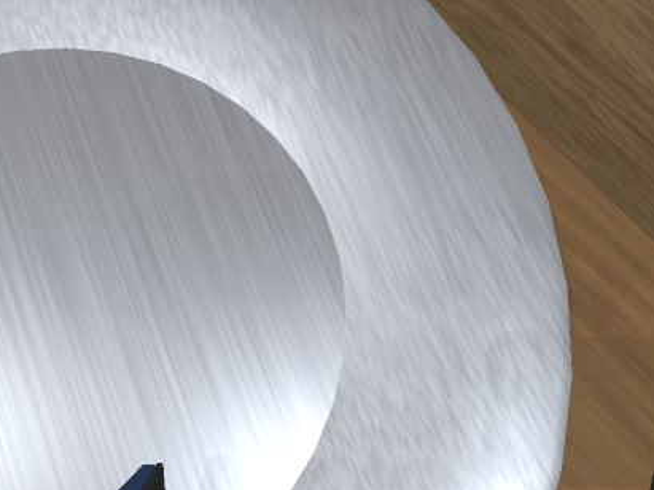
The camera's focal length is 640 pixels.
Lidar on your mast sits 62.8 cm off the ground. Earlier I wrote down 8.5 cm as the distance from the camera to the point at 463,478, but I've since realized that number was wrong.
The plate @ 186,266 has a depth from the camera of 16.6 cm.
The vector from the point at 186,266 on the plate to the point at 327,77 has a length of 6.4 cm.
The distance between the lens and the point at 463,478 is 14.8 cm.
